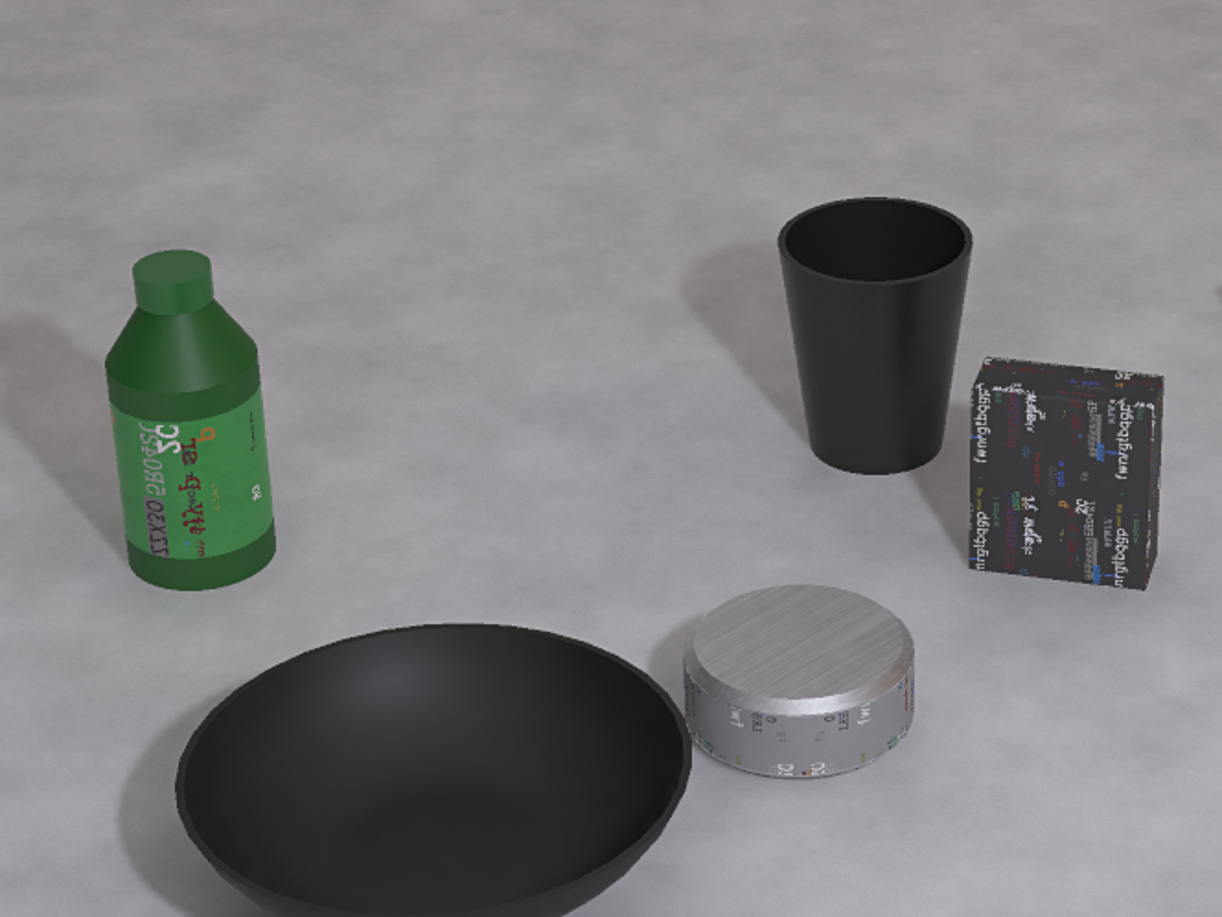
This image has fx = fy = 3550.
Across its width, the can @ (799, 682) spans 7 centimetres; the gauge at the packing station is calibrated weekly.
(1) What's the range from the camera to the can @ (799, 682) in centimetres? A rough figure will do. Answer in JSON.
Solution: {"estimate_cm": 108}
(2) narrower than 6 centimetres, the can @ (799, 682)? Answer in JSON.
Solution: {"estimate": false}
